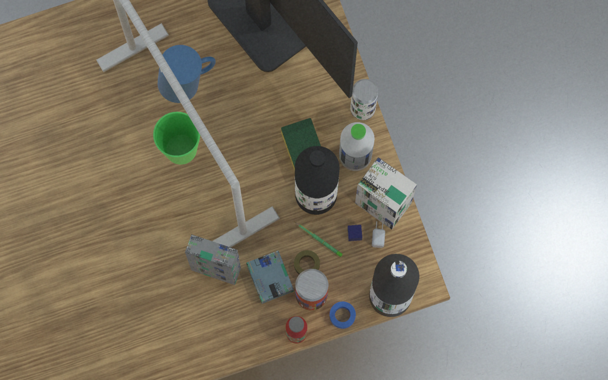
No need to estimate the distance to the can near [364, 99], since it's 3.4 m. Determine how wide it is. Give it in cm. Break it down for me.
Distance ~ 340.0 cm, as given
Opposite edges: (351, 97), (376, 101)
Span in the image = sqrt((376 - 351)**2 + (101 - 97)**2) = 25 px
Focal length ~ 1680 px
Actual span = distance * span in the image / focal length = 340.0 * 25 / 1680 = 5.1 cm
